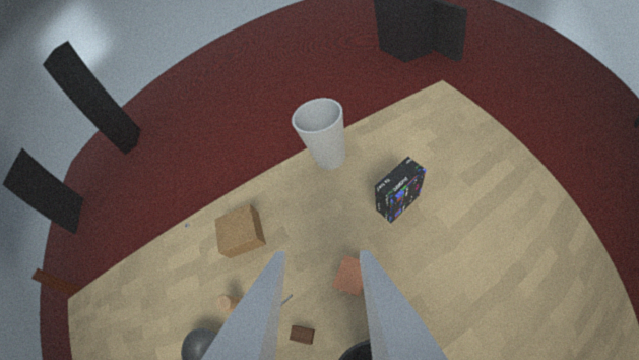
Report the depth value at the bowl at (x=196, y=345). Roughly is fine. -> 25 centimetres
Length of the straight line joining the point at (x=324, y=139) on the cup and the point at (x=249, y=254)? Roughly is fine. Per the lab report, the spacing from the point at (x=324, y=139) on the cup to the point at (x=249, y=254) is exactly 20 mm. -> I think there's been a mix-up: it looks like 20 centimetres, not 20 mm.
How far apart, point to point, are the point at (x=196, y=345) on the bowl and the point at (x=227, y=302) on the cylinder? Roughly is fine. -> 11 centimetres
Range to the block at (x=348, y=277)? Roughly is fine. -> 26 centimetres
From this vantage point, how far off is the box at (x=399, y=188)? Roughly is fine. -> 25 centimetres
